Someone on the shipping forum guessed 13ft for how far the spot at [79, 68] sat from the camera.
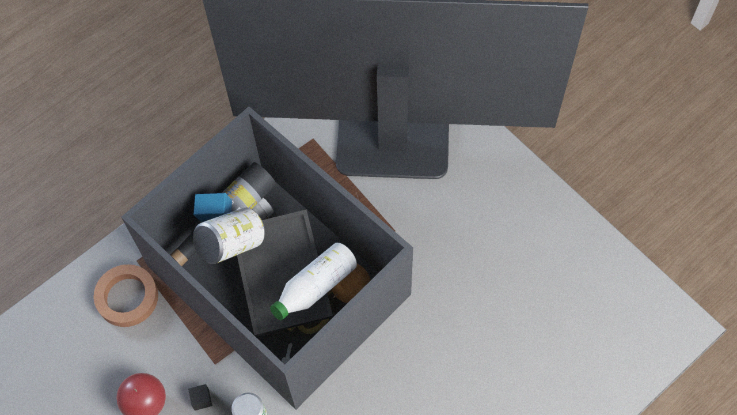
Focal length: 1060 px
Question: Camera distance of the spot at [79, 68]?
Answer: approximately 9.6ft

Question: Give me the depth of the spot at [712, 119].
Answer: approximately 9.2ft

